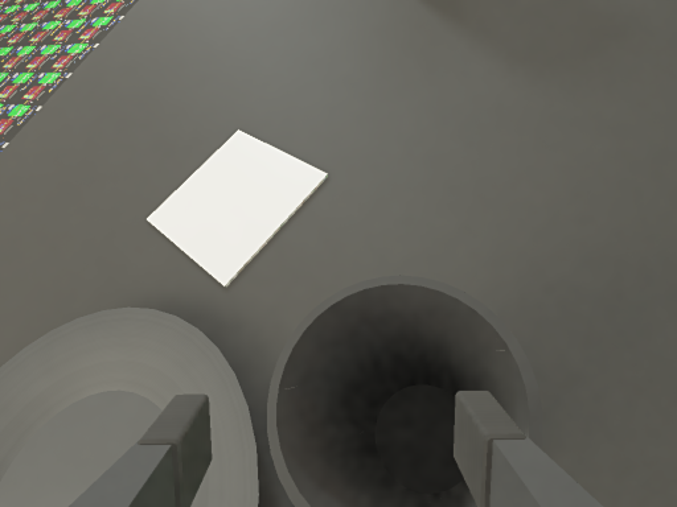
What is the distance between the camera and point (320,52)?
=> 370 millimeters
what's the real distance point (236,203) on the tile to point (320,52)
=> 177 millimeters
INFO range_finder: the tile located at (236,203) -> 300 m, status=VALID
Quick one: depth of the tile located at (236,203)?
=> 300 m can't be right. It looks like about 298 millimeters.
